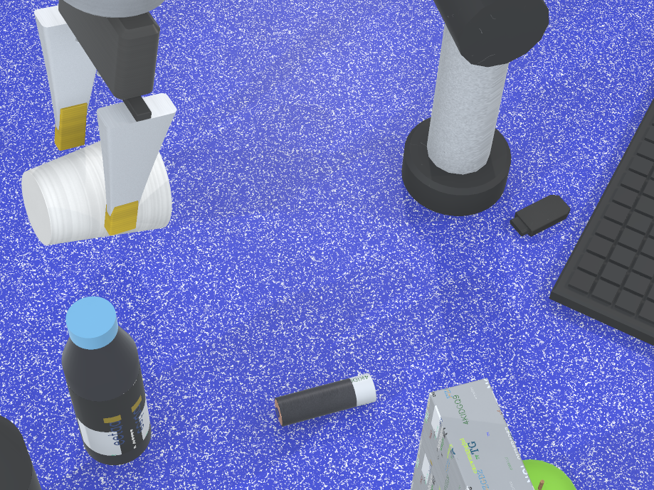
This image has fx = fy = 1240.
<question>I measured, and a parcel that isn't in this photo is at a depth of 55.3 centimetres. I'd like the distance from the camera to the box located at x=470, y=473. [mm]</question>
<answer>663</answer>
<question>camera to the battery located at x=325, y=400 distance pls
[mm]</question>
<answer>873</answer>
